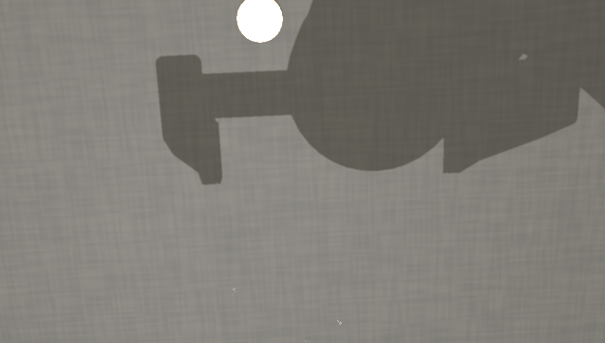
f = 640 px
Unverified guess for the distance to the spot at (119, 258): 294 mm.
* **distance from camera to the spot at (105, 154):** 314 mm.
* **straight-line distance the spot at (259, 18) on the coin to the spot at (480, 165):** 131 mm.
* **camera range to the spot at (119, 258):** 327 mm.
